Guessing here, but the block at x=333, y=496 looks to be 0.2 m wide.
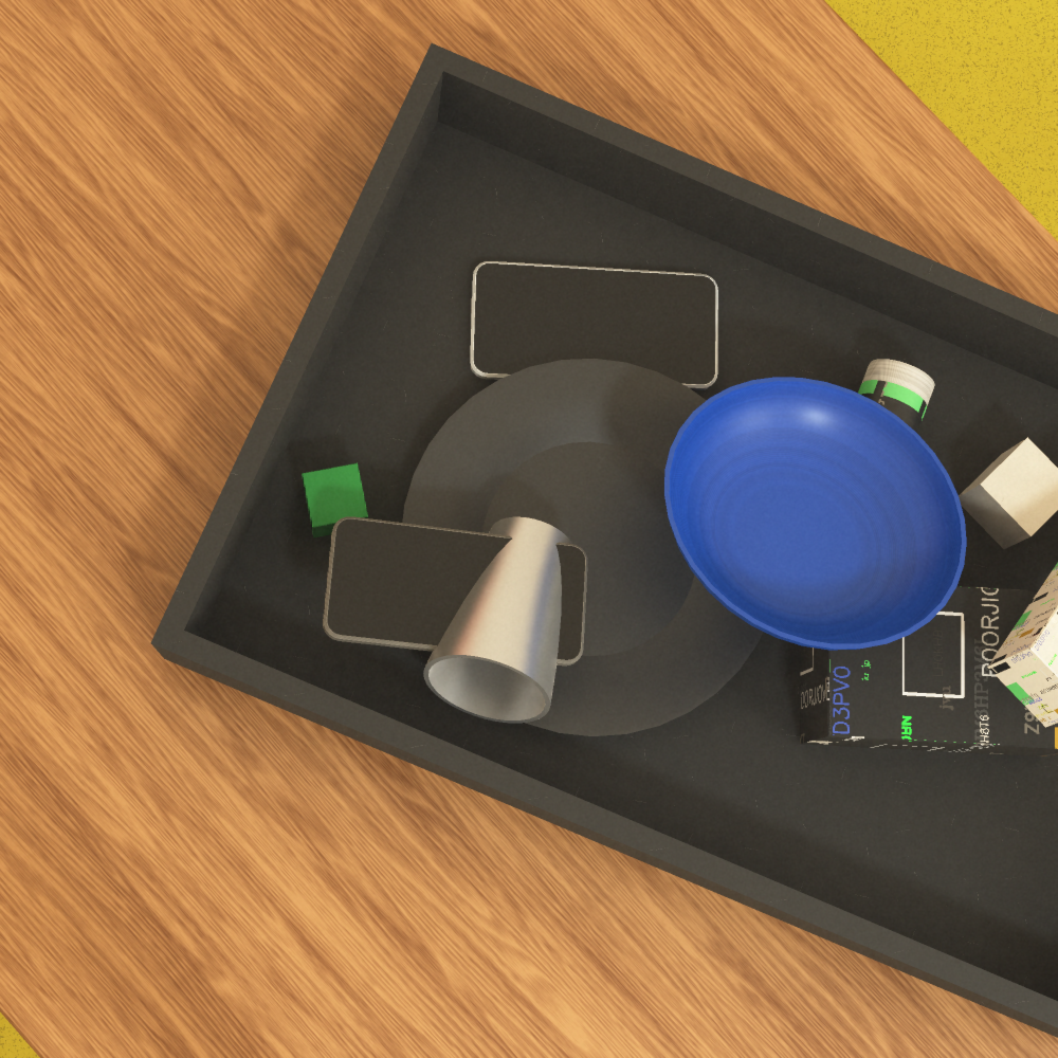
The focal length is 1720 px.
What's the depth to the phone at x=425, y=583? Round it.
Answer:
about 0.99 m
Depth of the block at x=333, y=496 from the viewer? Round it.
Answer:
about 1.03 m
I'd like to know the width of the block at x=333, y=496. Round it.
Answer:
about 0.03 m
